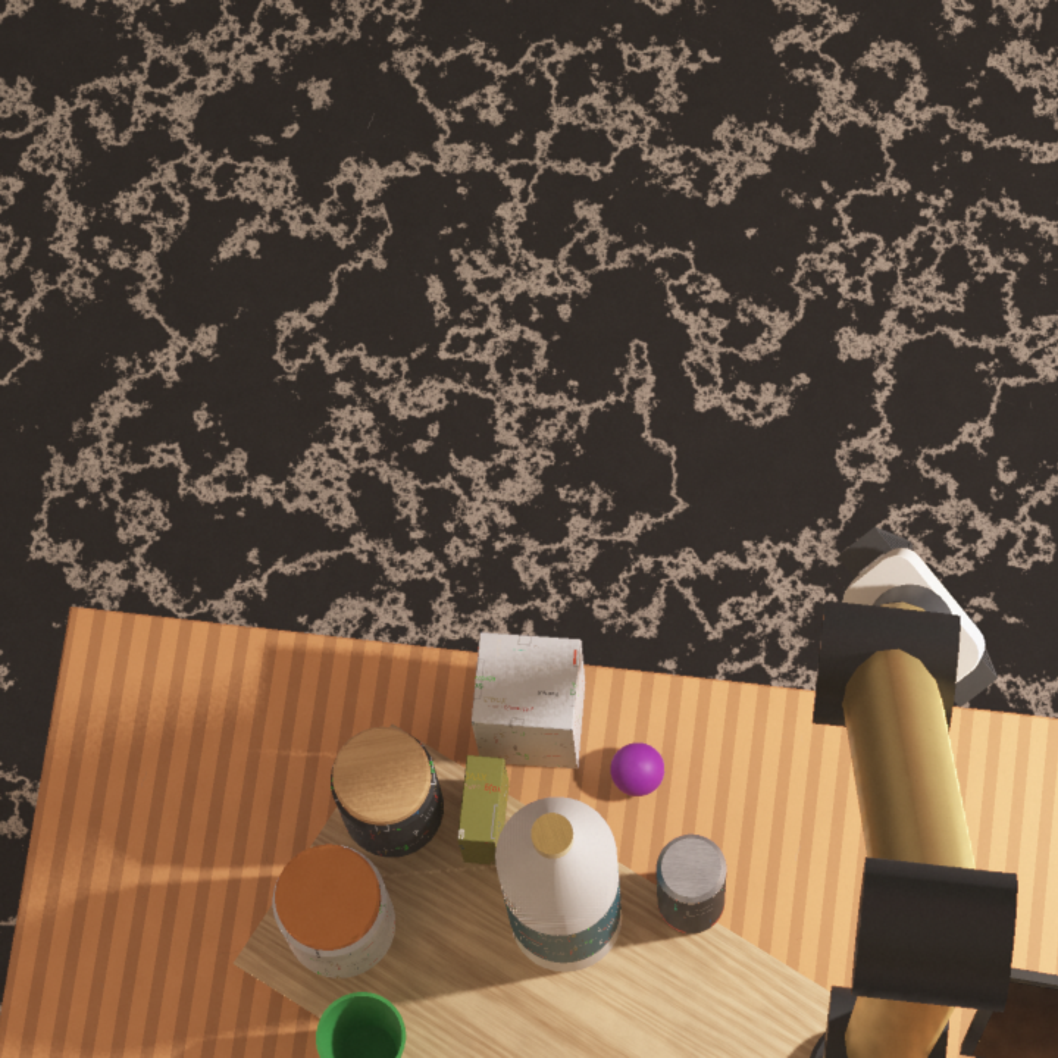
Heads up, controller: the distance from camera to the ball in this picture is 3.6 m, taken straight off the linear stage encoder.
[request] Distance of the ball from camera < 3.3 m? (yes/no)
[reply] no
